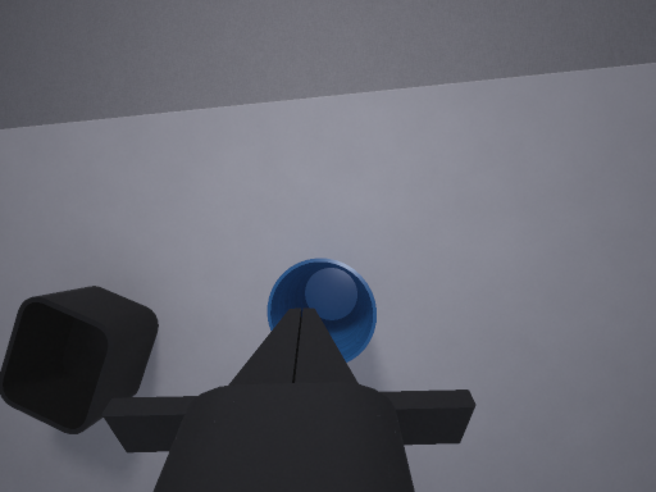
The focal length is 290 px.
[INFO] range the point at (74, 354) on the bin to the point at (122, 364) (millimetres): 111
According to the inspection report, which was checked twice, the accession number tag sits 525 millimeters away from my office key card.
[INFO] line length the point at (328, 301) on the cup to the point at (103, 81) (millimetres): 1573
